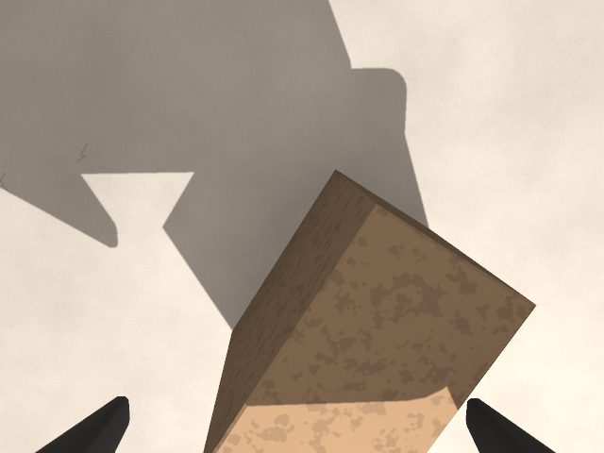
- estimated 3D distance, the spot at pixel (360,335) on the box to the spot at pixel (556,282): 14 cm.
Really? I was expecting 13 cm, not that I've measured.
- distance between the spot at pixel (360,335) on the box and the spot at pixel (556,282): 14 cm.
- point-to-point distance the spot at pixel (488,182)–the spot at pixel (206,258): 12 cm.
